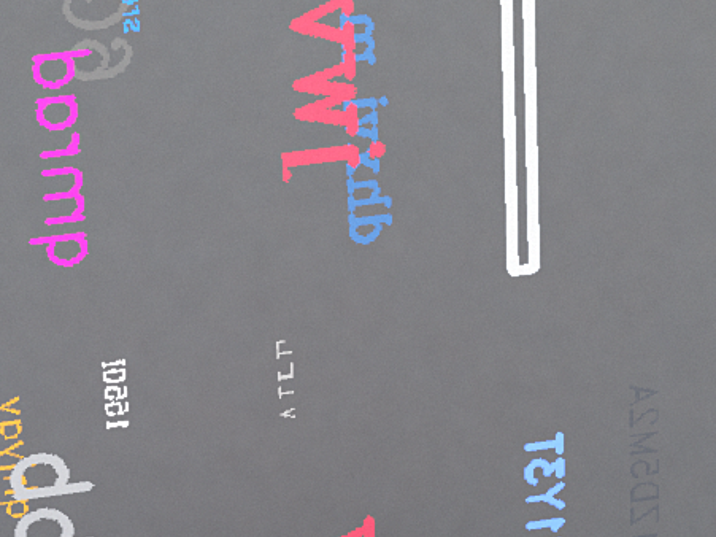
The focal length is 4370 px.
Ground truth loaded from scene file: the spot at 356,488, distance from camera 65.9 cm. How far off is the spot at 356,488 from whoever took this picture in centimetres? 65.9 cm
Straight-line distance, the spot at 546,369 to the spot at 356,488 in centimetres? 3.4 cm
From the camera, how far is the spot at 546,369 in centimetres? 65.6 cm
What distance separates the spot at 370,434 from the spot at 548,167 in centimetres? 5 cm
